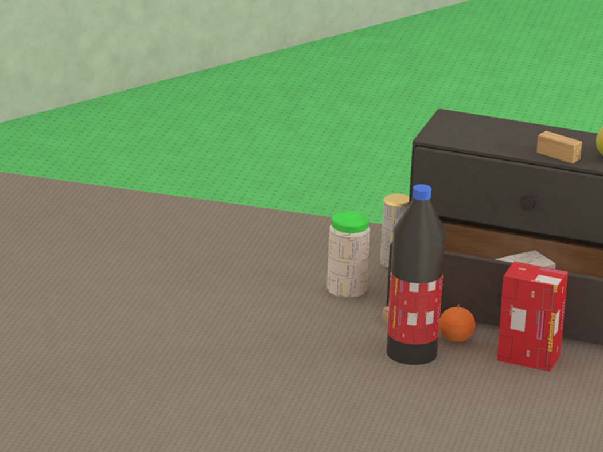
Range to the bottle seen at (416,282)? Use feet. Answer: 13.8 feet
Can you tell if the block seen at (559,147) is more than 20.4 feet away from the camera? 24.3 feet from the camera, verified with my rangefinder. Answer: yes
